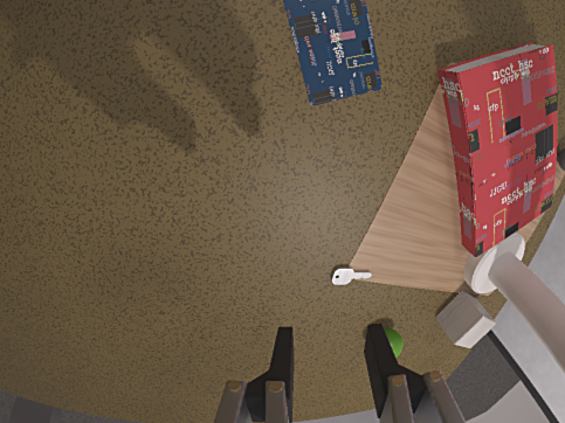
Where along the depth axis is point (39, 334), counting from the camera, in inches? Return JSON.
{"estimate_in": 10}
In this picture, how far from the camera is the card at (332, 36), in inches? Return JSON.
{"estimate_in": 6.7}
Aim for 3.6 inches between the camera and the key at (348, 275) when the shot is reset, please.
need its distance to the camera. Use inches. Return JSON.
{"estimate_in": 10.4}
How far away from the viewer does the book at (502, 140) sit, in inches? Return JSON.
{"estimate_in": 7.7}
